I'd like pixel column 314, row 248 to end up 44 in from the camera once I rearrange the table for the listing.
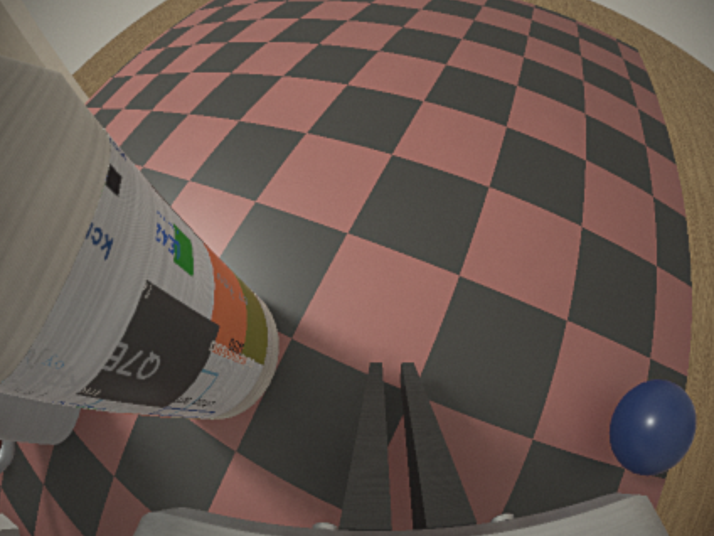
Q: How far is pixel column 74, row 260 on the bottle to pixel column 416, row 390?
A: 4.1 in
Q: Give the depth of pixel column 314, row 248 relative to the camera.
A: 6.5 in
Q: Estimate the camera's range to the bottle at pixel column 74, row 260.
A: 1.6 in
